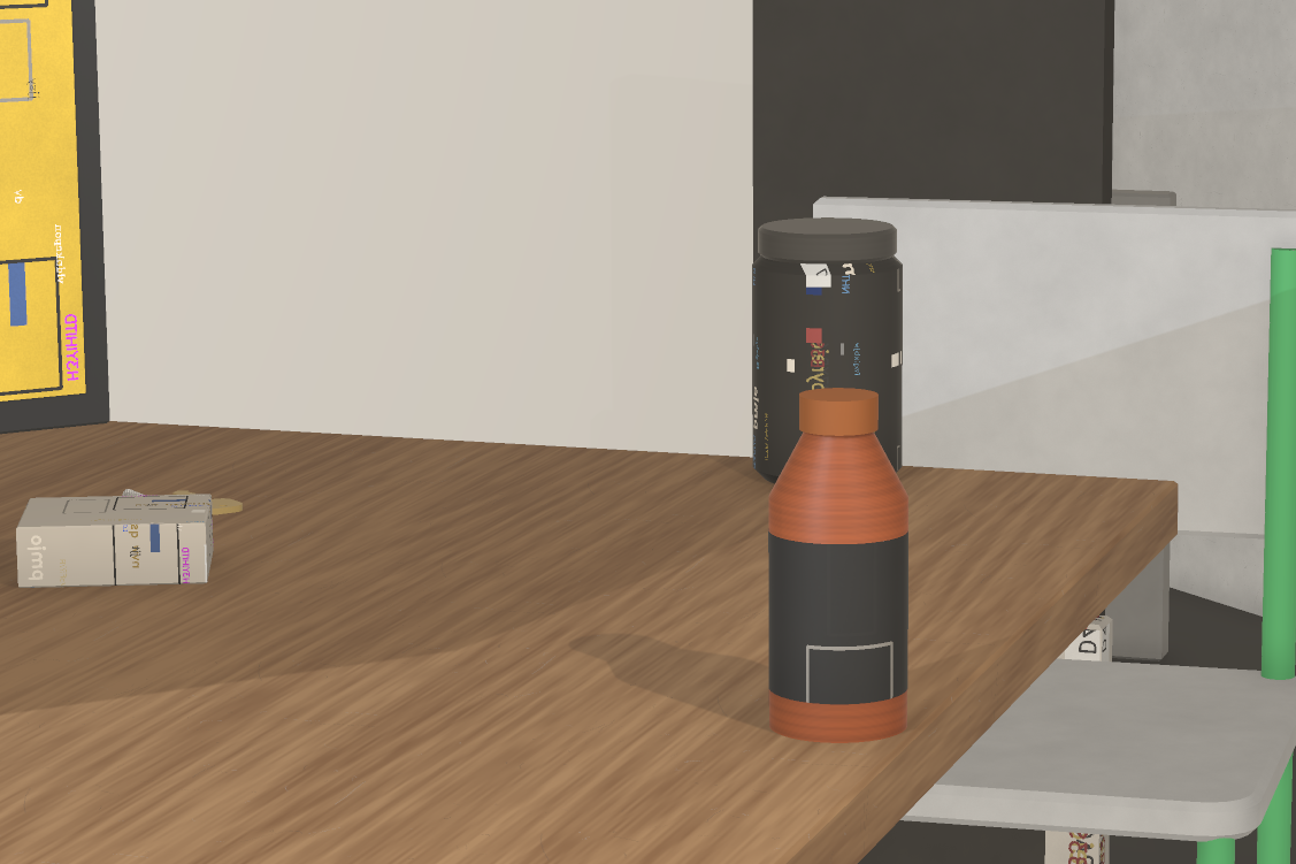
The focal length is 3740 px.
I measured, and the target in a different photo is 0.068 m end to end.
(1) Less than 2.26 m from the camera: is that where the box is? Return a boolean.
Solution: True
